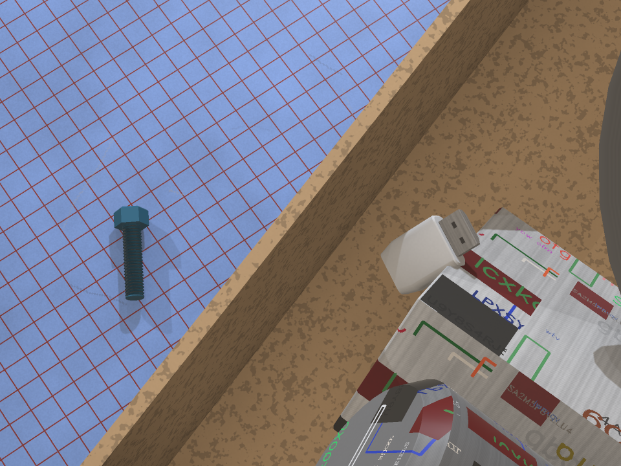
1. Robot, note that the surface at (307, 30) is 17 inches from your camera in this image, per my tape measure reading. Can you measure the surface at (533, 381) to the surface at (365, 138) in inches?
2.8 inches
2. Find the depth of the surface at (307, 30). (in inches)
17 inches
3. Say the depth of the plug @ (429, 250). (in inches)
13.5 inches
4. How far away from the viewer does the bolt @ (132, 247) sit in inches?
15.8 inches
